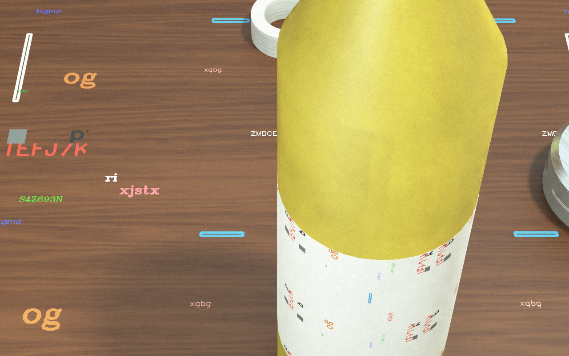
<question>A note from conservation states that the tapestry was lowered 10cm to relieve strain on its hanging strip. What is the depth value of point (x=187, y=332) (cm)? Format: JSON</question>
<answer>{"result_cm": 61.1}</answer>
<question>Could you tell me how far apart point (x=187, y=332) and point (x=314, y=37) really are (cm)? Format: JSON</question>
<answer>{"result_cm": 26.1}</answer>
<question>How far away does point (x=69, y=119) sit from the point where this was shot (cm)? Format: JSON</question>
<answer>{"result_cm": 71.4}</answer>
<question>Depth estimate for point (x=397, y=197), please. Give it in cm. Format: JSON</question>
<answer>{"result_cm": 42.2}</answer>
